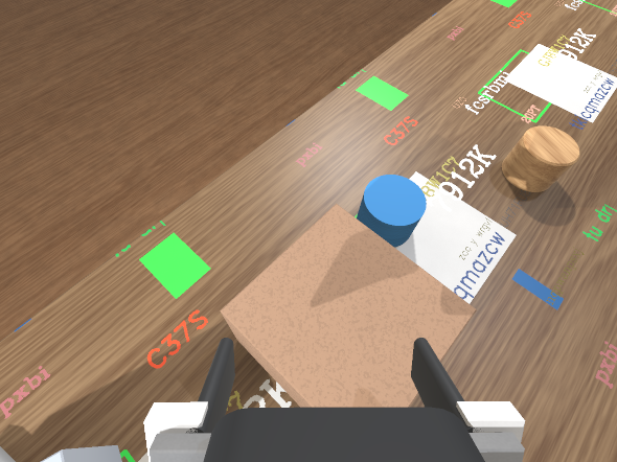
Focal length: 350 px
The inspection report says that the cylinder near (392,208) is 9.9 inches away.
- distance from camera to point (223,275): 10.1 inches
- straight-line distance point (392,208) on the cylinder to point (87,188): 58.5 inches
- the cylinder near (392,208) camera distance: 9.9 inches
